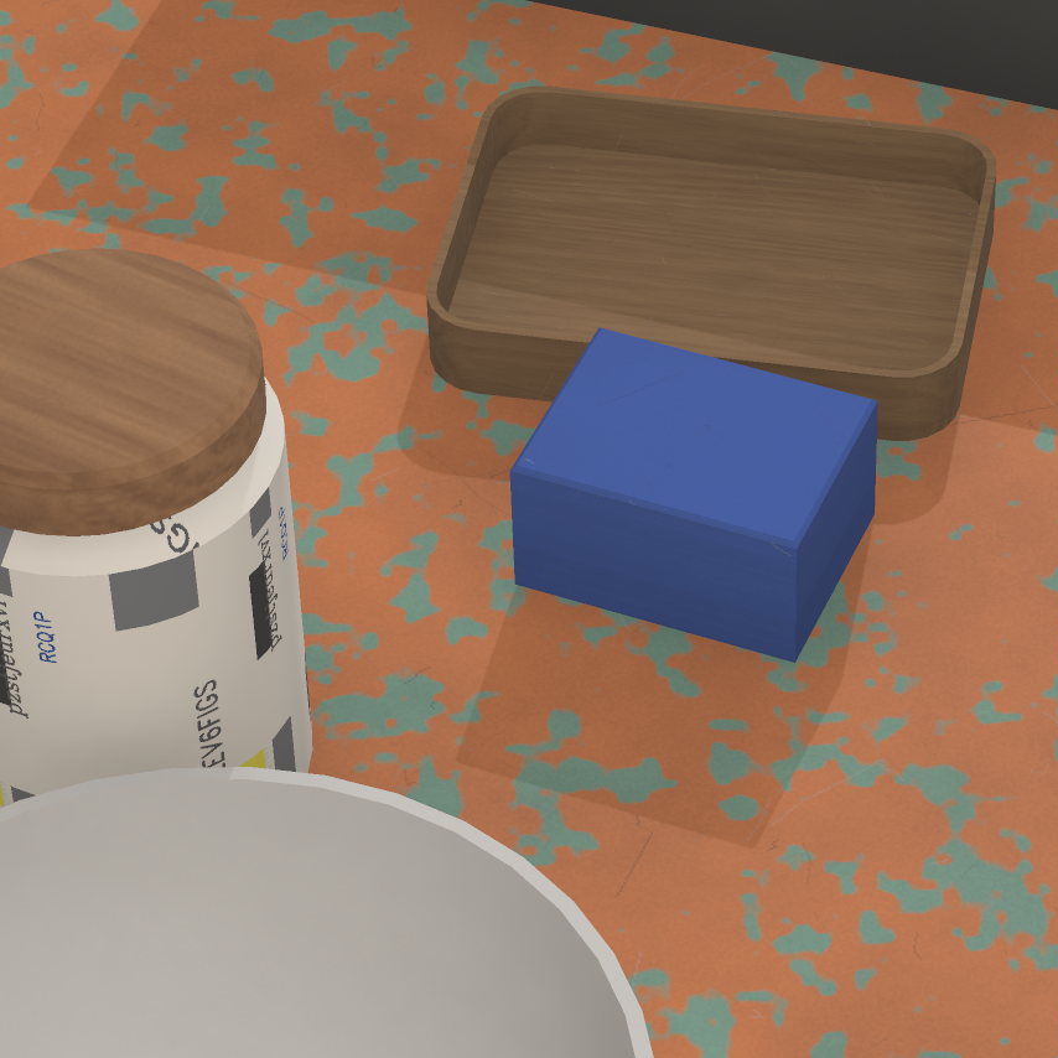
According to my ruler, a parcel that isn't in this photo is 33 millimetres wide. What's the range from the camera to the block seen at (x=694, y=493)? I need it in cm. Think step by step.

Real span ~ 7.0 cm
Edge pixels: (526, 445), (860, 538)
Span in pixels = sqrt((860 - 526)**2 + (538 - 445)**2) = 347 px
Focal length ~ 4670 px
Depth = focal length * real span / span in pixels = 4670 * 7.0 / 347 = 94.2 cm
